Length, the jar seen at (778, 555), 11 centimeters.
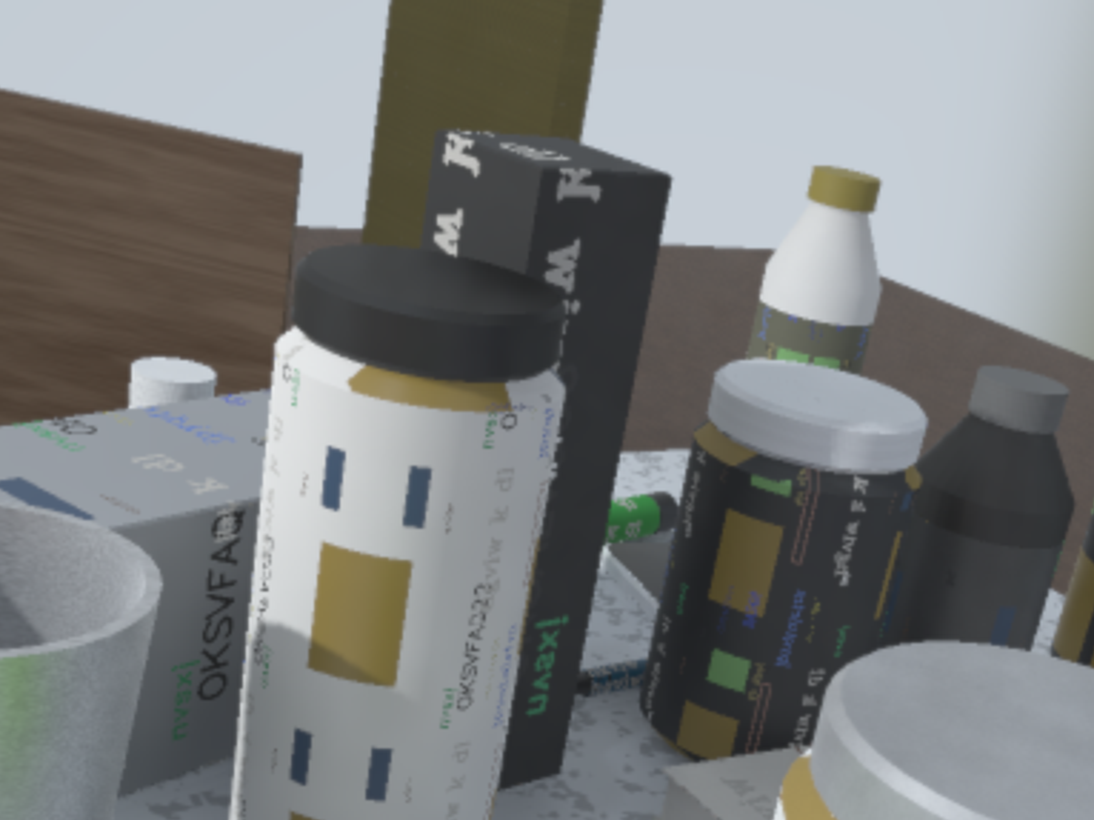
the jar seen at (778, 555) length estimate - 11 centimeters
